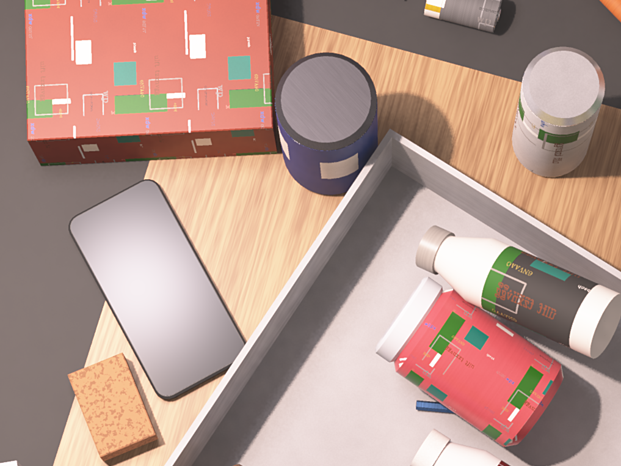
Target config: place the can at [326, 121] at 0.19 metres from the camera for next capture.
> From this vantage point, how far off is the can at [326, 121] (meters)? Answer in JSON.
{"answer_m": 1.51}
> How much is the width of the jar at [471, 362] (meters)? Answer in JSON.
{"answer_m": 0.07}
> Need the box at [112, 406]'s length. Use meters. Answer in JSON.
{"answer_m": 0.06}
